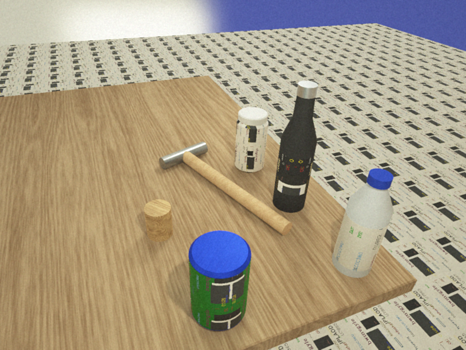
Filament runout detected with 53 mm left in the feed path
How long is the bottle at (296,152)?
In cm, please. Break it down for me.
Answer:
Distance ≈ 58.3 cm
Edges: (284, 211), (310, 81)
Size in the image = √((310 − 284)² + (211 − 81)²) = 133 px
Focal length ≈ 350 px
Physical size = distance × size in the image ÷ focal length = 58.3 × 133 ÷ 350 = 22.2 cm
